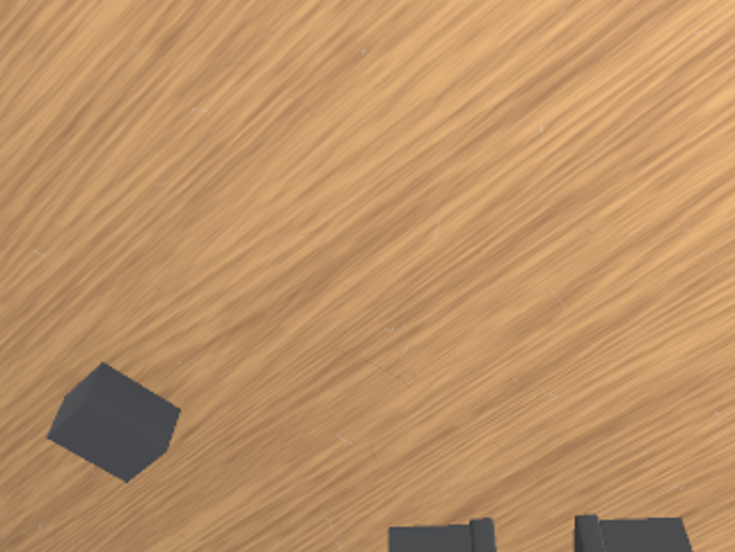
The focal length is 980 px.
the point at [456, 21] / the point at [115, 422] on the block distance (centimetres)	19
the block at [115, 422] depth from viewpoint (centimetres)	37
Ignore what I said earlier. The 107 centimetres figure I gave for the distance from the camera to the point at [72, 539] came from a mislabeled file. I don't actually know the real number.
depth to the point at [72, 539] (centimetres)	45
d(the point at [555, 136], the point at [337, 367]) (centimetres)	13
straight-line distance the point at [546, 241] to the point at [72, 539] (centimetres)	26
